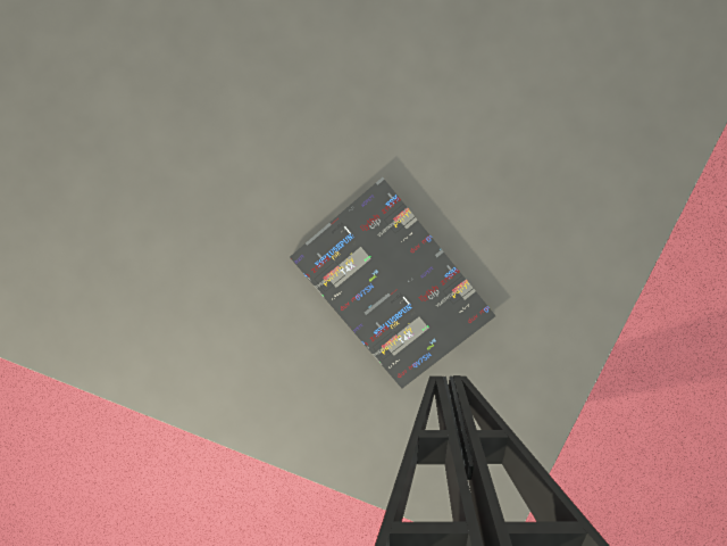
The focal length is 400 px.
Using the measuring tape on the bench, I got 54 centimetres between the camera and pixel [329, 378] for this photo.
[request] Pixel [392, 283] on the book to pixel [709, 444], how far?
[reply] 167 centimetres.
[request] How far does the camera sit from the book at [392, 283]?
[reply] 50.5 centimetres.
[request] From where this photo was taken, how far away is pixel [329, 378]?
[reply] 54 centimetres.
